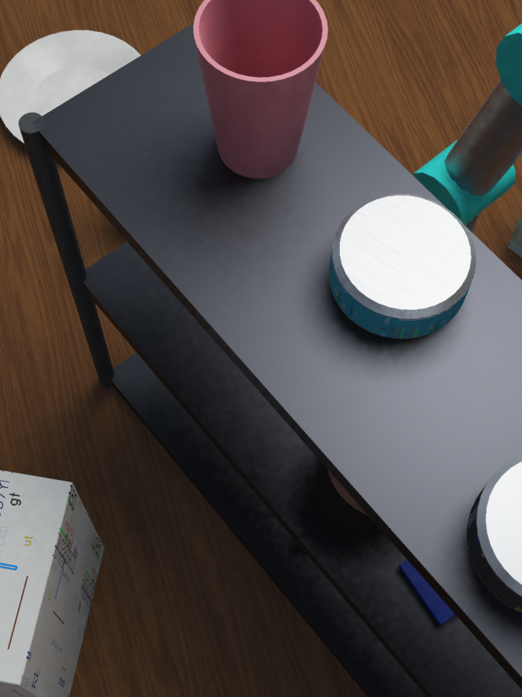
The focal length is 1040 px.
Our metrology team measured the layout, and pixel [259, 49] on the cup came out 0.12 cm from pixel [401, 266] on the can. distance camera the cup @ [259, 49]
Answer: 64.4 cm
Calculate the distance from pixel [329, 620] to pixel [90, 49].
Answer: 72.3 cm
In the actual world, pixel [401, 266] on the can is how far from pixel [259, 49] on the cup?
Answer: About 16.4 cm, going by the photo. Is 0.12 cm a typo?
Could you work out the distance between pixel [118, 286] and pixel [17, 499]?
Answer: 19.4 cm
